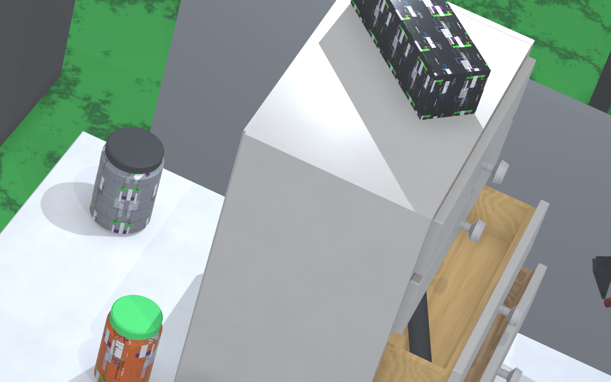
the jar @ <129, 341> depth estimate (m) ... 2.64
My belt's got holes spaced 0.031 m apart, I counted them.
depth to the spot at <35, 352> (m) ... 2.73
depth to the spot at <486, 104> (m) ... 2.49
